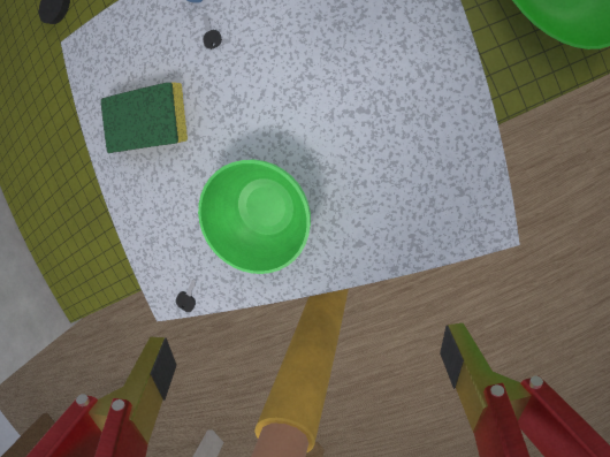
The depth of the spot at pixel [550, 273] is 1248 mm.
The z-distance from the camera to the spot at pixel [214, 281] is 442 mm.
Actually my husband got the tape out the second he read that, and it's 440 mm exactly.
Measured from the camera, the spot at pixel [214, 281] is 440 mm away.
